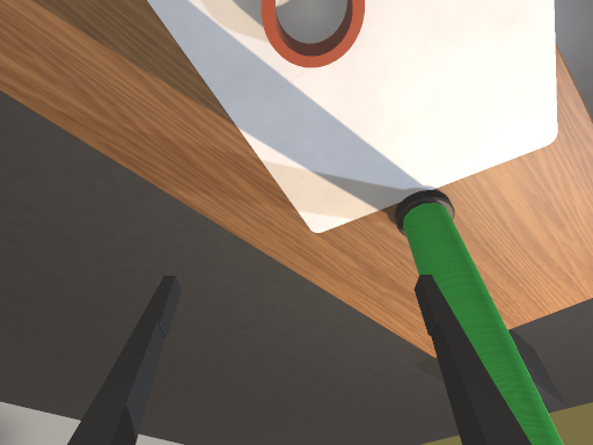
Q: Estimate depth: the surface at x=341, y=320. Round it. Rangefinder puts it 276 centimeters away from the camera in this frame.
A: 276 centimeters, as you mentioned.
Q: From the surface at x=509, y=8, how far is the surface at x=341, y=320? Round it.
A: I get 257 centimeters.
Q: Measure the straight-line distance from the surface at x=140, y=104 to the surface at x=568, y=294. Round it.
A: 104 centimeters
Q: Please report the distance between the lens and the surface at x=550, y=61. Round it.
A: Depth: 47 centimeters.
